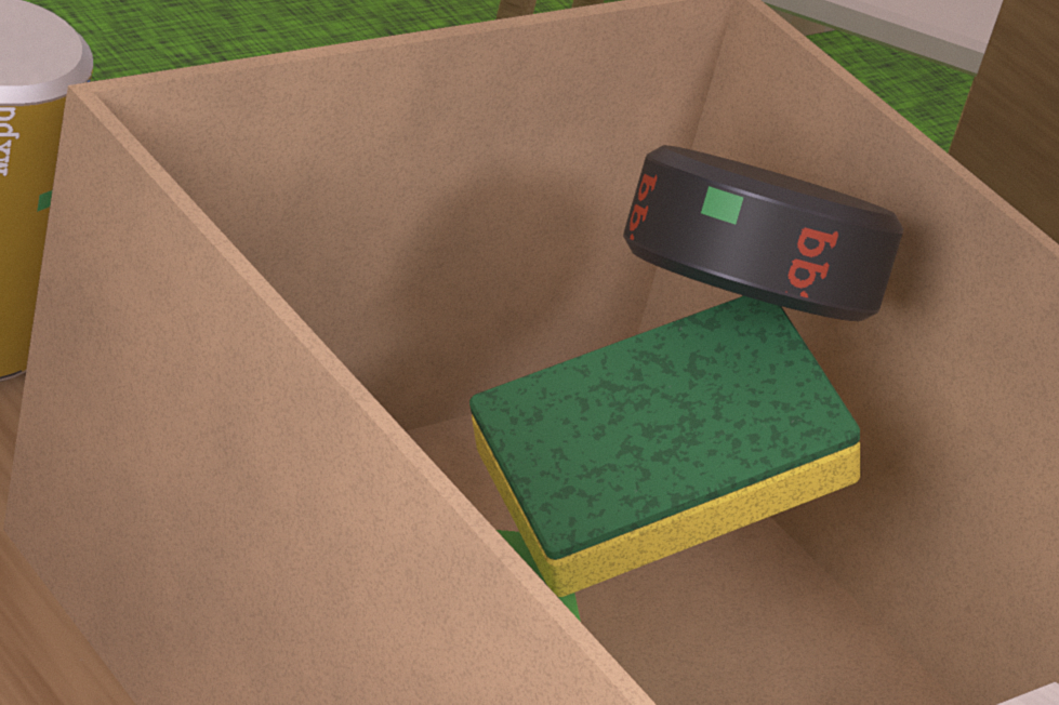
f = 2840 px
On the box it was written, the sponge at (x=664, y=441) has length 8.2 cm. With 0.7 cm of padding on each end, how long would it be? 9.6 cm
